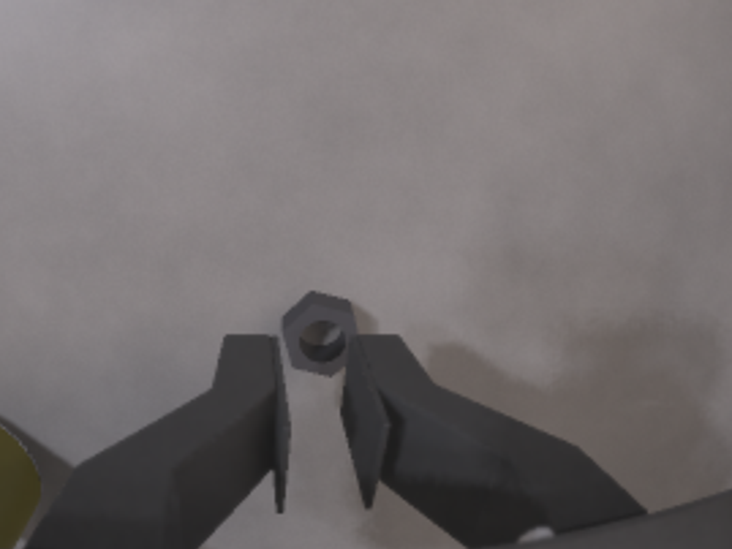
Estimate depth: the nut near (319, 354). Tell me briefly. Somewhere near 5.9 inches.
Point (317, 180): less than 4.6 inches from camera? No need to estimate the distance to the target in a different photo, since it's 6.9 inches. no
